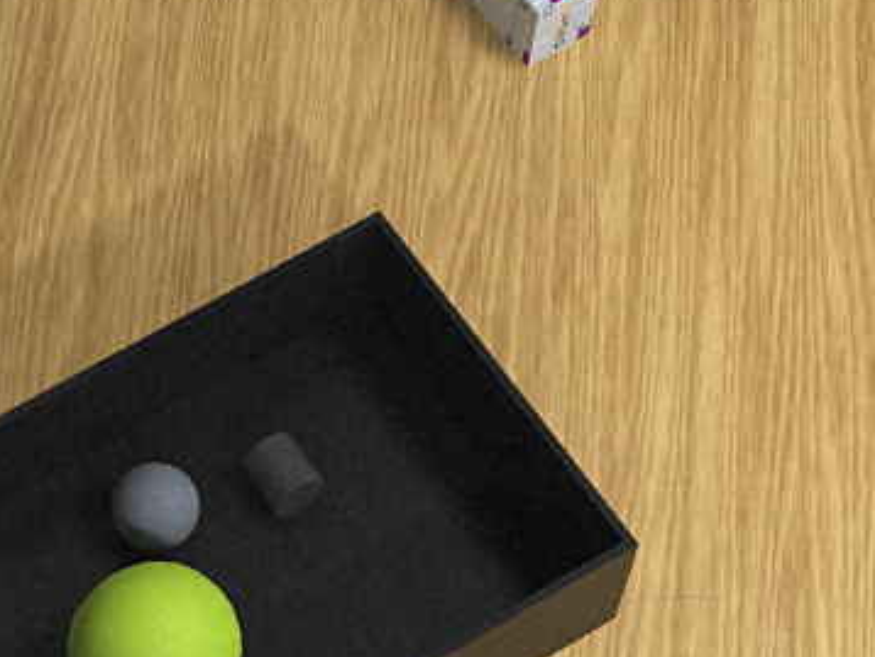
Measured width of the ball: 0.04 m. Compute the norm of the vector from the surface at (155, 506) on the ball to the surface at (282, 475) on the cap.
0.07 m
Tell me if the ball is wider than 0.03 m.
yes
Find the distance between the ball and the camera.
1.69 m
